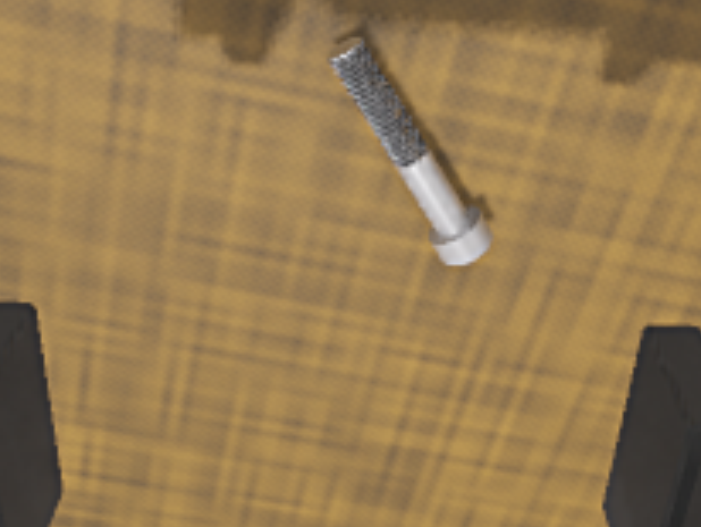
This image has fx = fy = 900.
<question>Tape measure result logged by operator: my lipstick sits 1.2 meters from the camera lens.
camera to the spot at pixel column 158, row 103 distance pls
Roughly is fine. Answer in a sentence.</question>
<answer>The depth of the spot at pixel column 158, row 103 is 0.18 meters.</answer>
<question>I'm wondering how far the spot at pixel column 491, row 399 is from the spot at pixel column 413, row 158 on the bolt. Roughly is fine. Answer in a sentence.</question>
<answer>A string stretched from the spot at pixel column 413, row 158 on the bolt to the spot at pixel column 491, row 399 would measure 0.08 meters.</answer>
